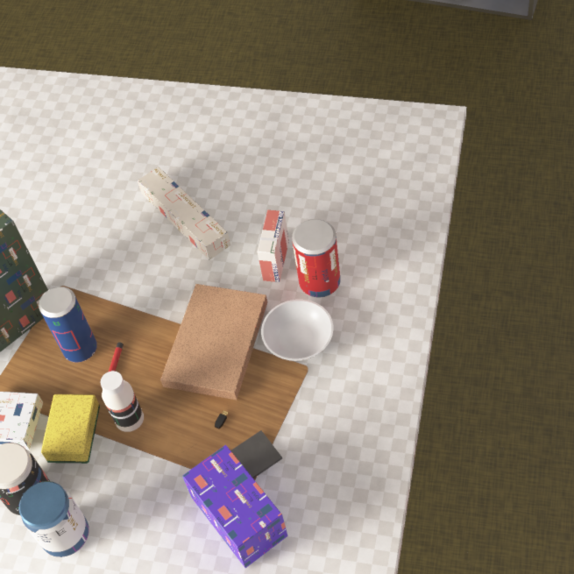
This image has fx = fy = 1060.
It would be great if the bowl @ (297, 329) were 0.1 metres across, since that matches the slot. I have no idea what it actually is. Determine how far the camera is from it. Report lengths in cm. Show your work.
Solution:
Real span ≈ 10.7 cm
Opposite edges: (261, 329), (332, 329)
Apparent span = 332 − 261 = 71 px
Distance from the camera = focal length × real span / apparent span = 1060 × 10.7 / 71 = 159.7 cm
